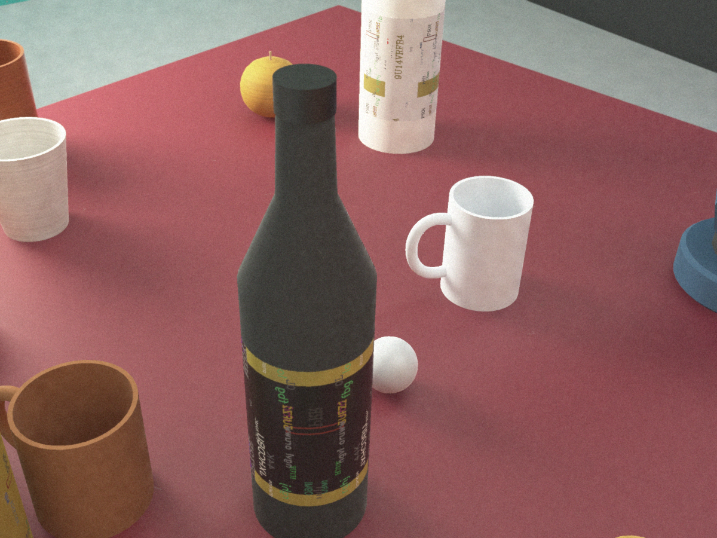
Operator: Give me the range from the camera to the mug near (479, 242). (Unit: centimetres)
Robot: 70.7 cm
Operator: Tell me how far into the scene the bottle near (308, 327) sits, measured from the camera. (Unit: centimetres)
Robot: 44.3 cm
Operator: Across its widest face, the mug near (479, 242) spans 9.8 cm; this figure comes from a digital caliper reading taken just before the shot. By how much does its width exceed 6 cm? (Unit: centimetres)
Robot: 3.8 cm
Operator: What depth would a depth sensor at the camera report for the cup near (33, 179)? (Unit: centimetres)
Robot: 77.1 cm
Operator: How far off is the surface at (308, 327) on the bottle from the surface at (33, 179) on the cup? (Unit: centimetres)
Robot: 43.6 cm
